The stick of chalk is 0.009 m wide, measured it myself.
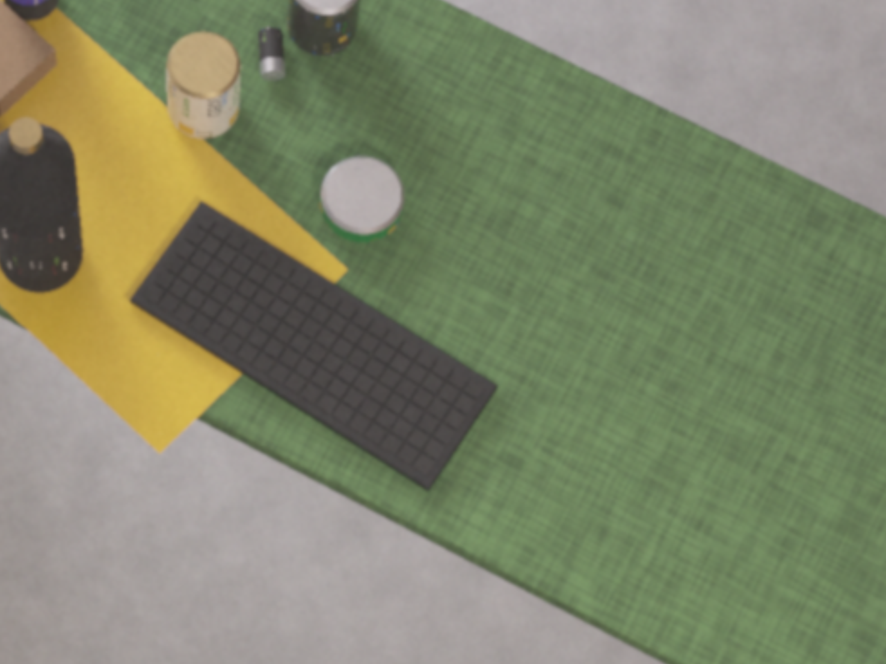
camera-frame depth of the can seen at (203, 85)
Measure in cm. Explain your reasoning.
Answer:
True size ≈ 7.1 cm
Edge pixels: (168, 85), (239, 85)
Size in the image = 239 - 168 = 71 px
Focal length ≈ 3050 px
Depth = focal length · true size / size in the image = 3050 · 7.1 / 71 = 305.0 cm
